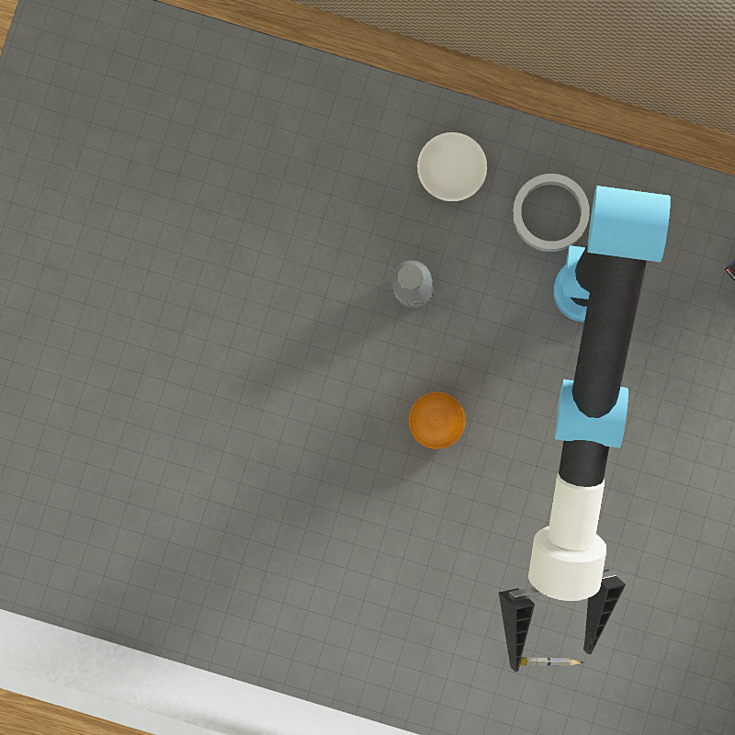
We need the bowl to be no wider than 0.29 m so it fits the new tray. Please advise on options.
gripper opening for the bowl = 0.09 m
